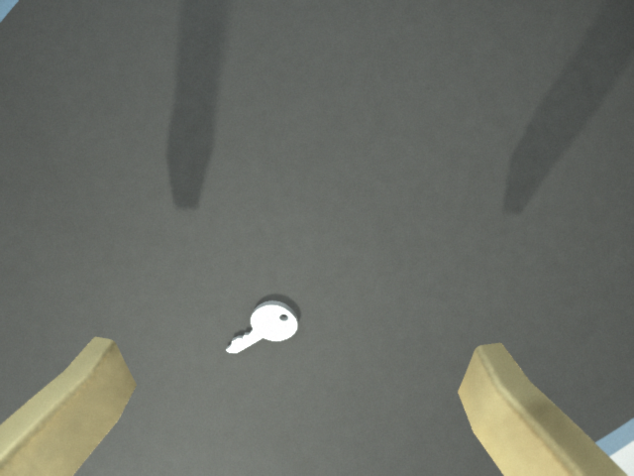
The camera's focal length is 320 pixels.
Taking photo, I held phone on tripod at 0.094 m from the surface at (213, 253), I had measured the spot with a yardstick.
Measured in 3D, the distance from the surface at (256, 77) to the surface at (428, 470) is 0.226 m.
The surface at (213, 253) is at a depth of 0.094 m.
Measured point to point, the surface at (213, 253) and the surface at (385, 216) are 0.052 m apart.
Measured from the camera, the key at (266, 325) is 0.102 m away.
